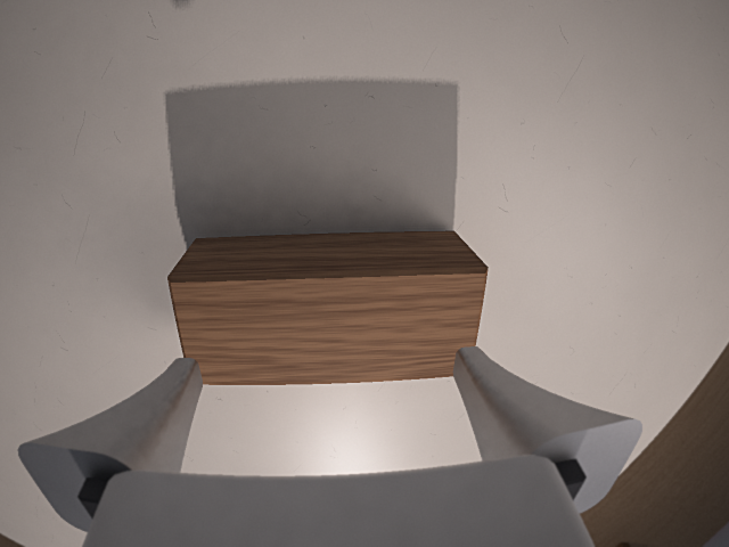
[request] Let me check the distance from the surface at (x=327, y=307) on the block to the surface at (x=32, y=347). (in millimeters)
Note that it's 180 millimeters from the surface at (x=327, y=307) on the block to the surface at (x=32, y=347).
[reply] 180 millimeters
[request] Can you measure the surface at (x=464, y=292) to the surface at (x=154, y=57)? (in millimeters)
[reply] 150 millimeters
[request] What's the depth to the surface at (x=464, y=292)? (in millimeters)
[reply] 148 millimeters
